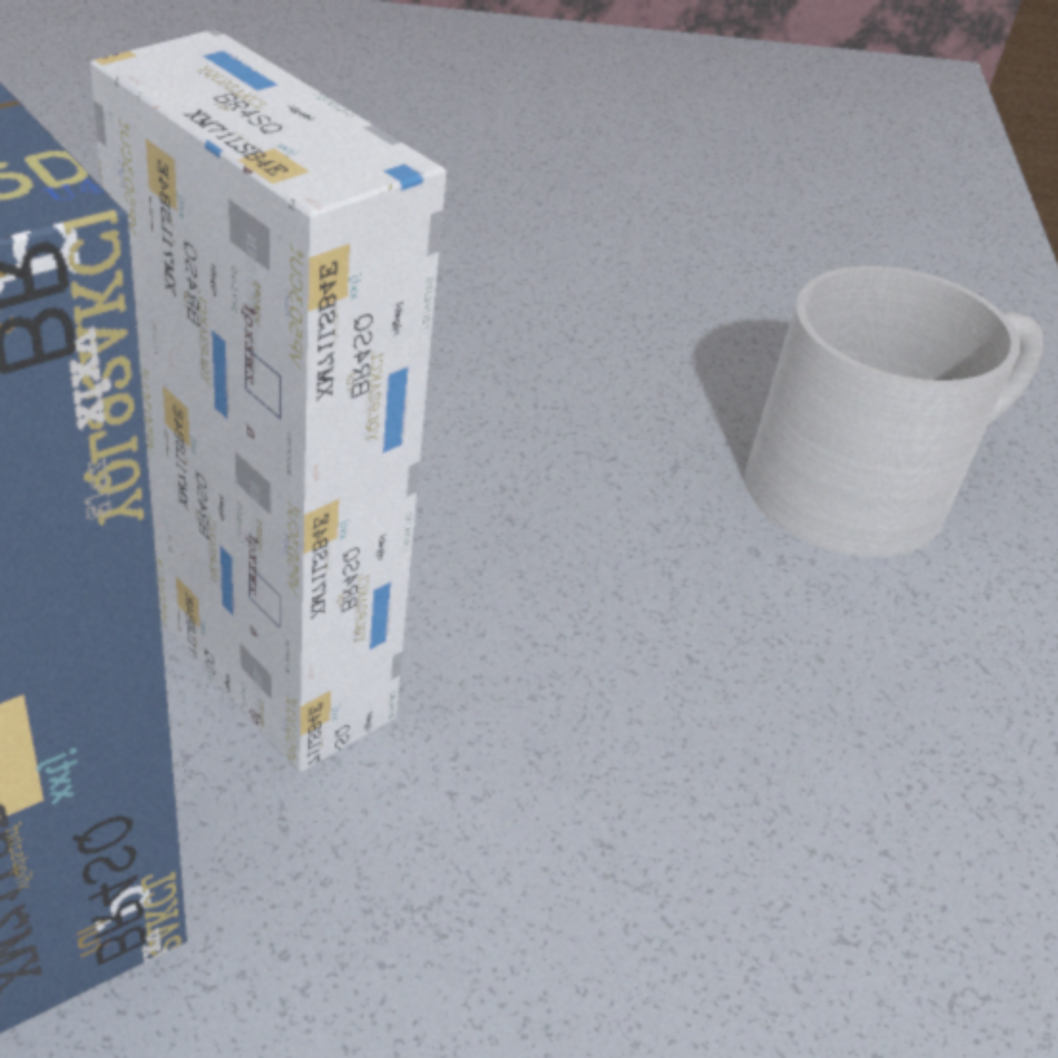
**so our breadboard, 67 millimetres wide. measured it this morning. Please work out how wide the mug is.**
73 millimetres

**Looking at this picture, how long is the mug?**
107 millimetres

